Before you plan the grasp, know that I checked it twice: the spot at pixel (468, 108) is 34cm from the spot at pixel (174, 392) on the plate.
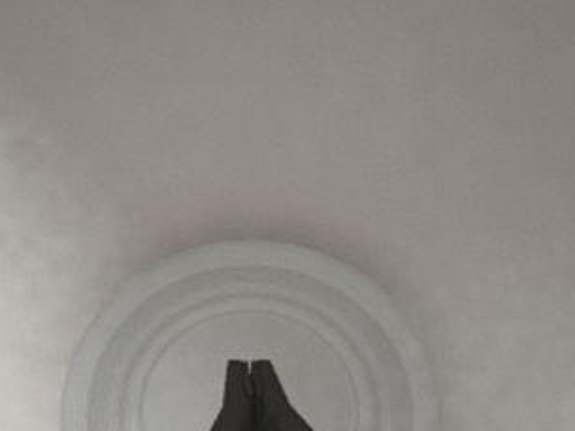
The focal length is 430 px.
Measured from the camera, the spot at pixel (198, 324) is 35.7cm away.
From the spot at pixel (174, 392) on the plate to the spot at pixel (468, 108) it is 34cm.
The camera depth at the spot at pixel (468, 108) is 37.9cm.
